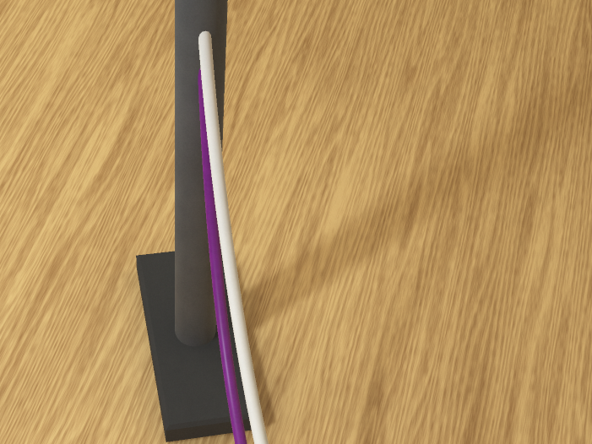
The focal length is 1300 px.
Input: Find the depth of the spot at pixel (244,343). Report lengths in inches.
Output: 21.4 in
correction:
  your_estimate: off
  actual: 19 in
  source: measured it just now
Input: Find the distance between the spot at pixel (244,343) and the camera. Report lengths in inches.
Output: 19 in
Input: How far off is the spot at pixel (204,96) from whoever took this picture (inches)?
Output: 19.6 in
